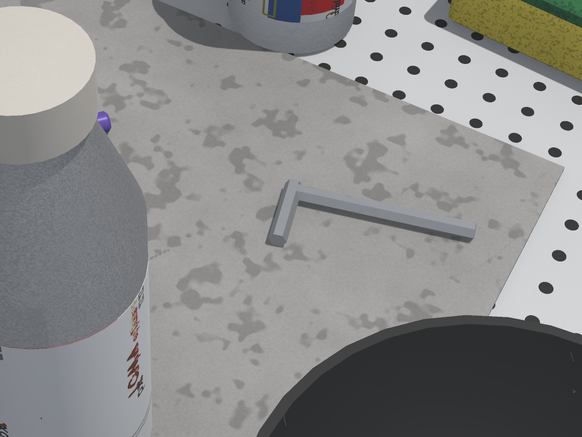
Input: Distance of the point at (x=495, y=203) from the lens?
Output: About 16.8 inches from the camera.
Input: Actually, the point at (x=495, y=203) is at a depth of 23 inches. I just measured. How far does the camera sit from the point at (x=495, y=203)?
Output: 23 inches.
